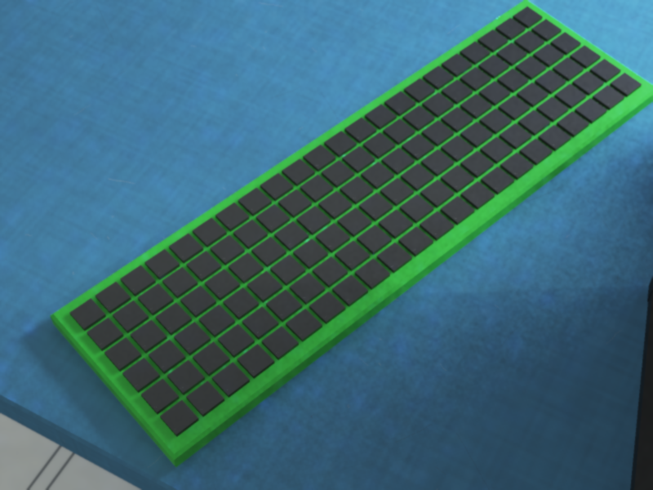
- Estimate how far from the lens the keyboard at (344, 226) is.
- 70.8cm.
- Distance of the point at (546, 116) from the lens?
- 76.3cm.
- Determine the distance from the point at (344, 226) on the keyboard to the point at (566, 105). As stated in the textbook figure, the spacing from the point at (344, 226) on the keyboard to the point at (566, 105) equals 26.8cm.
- 26.8cm.
